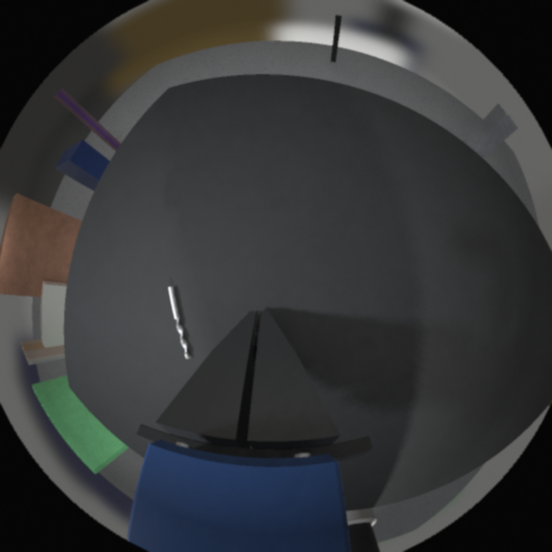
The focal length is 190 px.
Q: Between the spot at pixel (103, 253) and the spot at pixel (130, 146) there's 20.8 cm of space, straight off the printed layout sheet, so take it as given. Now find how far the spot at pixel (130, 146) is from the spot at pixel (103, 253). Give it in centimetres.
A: 20.8 cm
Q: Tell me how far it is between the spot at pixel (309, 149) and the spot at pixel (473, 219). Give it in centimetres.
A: around 26.2 cm
